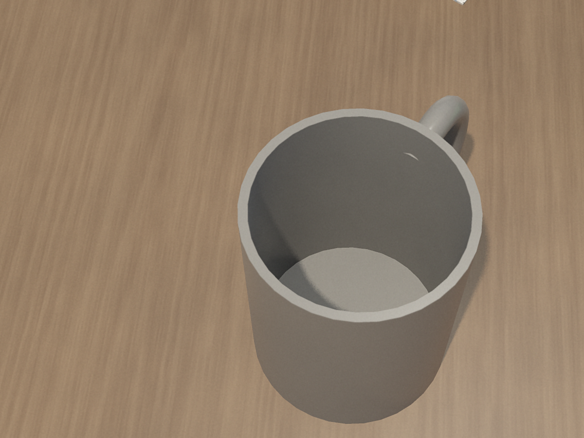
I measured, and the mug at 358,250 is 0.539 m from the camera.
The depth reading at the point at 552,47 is 0.609 m.
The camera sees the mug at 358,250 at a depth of 0.539 m.
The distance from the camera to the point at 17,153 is 0.58 m.
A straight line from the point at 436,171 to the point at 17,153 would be 0.263 m long.
